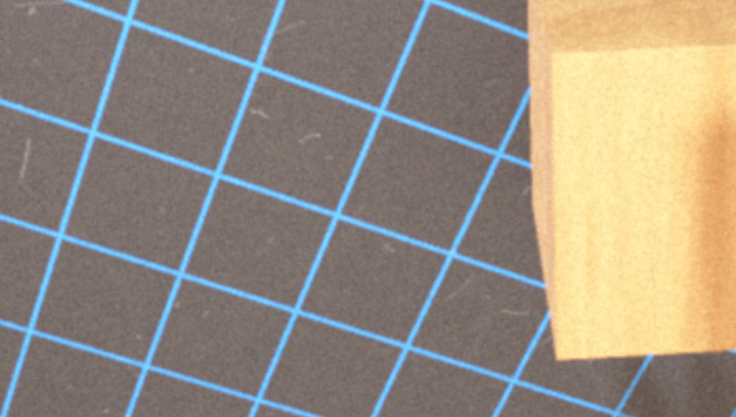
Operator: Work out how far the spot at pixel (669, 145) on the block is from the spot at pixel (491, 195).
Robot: 10.8 centimetres.
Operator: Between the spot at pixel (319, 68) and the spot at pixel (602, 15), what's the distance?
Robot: 10.3 centimetres.
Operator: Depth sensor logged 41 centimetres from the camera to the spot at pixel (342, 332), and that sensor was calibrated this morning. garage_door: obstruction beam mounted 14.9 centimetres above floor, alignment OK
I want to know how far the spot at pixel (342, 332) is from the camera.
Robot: 41 centimetres.
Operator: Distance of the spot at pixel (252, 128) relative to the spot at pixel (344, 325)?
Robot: 7.9 centimetres.
